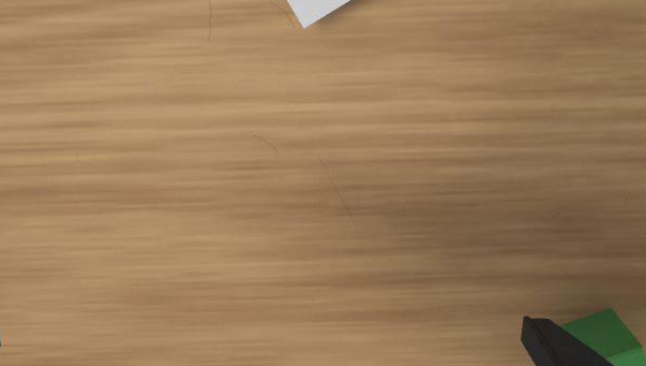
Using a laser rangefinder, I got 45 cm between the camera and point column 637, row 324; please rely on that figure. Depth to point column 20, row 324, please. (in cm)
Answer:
43 cm
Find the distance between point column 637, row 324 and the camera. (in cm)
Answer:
45 cm
